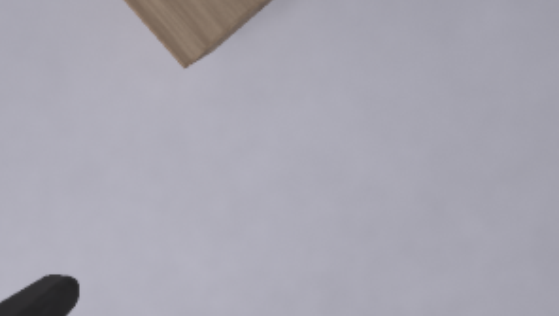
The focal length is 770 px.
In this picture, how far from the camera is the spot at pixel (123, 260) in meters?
It's roughly 0.278 meters from the lens.
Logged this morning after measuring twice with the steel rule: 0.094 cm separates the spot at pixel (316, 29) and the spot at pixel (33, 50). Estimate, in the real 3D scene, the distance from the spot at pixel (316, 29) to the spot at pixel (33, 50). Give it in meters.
It looks closer to 0.094 meters, so I'd double-check that 0.094 cm.
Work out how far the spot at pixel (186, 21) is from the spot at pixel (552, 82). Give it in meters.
Estimated: 0.122 meters.
